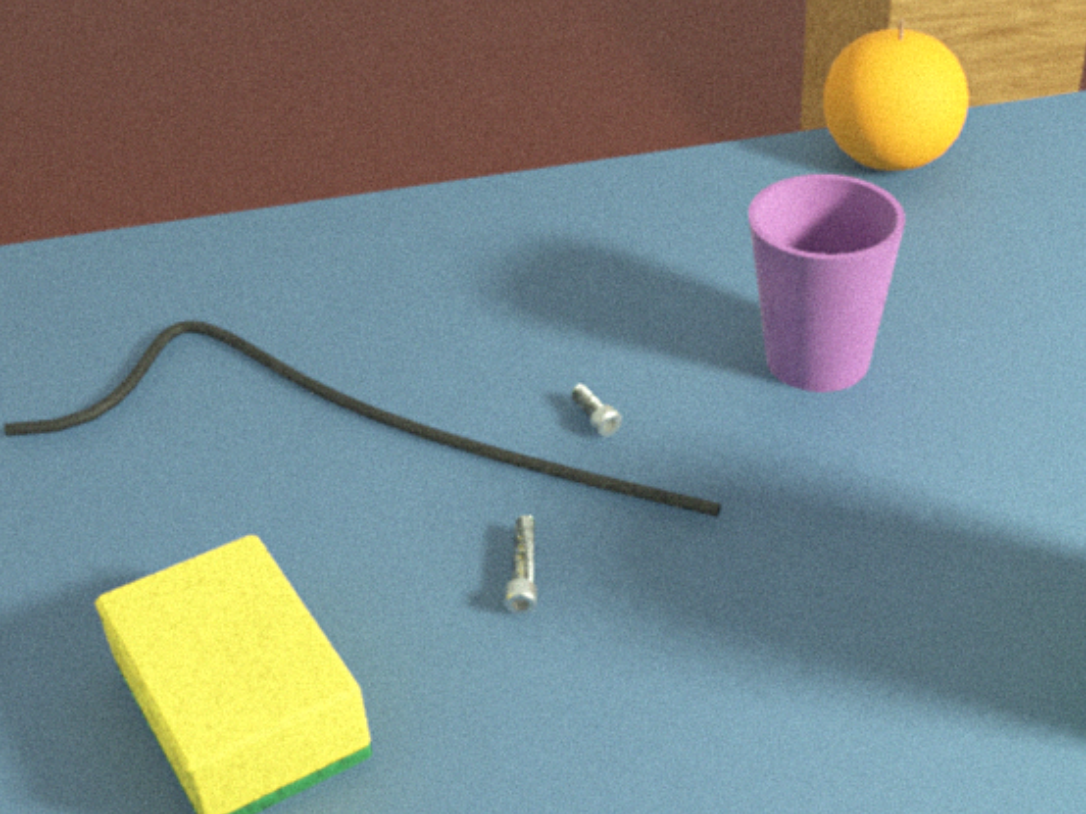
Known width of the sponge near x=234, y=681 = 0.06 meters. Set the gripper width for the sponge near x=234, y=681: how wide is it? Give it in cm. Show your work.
True size ≈ 6.0 cm (from the question)
No estimate is needed, so the answer is 6.0 cm.
